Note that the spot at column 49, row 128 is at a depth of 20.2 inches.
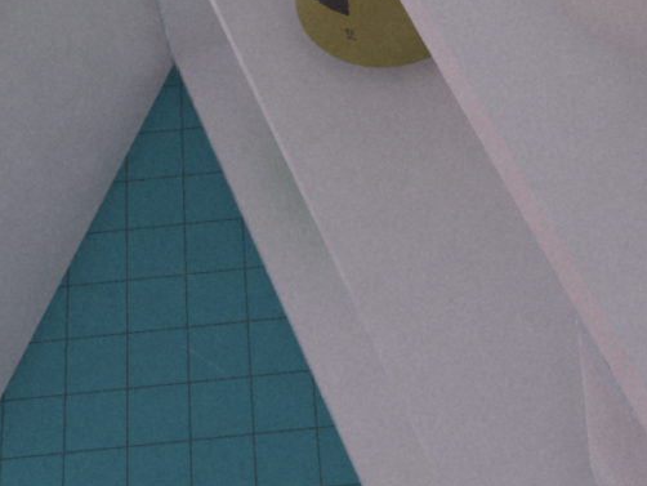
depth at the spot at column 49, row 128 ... 20.2 inches
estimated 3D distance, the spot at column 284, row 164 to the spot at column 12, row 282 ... 4.8 inches
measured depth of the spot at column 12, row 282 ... 20.4 inches
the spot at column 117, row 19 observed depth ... 21.4 inches
